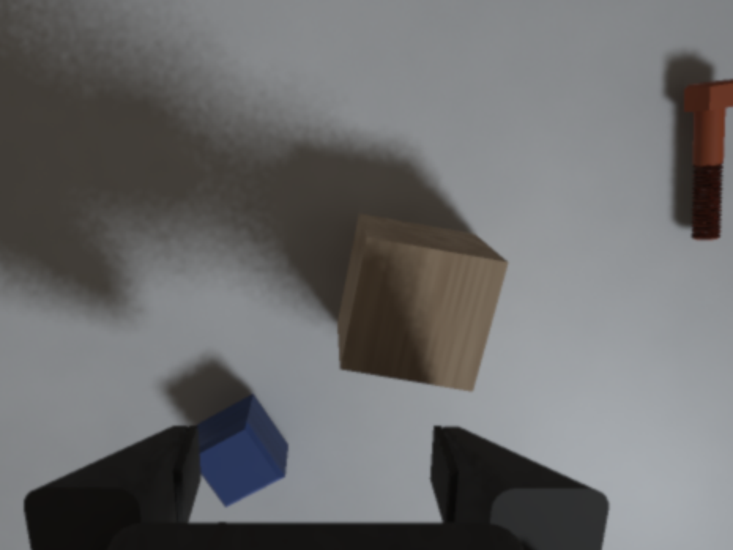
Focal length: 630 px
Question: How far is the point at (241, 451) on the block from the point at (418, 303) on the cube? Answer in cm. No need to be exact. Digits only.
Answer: 7

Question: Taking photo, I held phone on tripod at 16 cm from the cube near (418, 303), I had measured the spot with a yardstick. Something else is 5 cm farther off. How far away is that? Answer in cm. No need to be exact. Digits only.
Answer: 21

